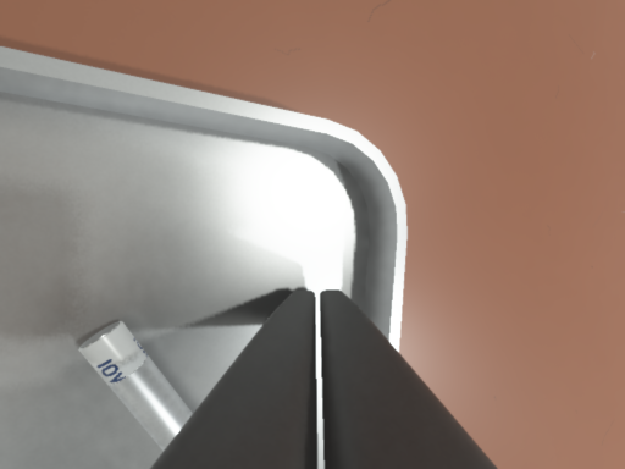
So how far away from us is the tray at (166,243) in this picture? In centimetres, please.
~8.4 centimeters
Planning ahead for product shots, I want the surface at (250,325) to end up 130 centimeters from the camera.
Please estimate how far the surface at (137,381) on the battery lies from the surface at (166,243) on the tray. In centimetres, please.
~3.7 centimeters
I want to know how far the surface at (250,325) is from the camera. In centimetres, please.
~9.5 centimeters
